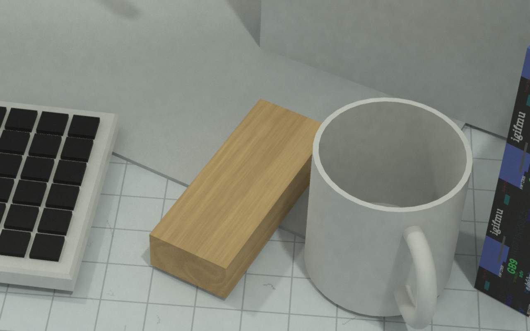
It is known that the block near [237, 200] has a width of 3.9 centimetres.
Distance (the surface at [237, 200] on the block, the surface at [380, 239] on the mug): 7.3 centimetres.
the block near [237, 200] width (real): 3.9 centimetres.
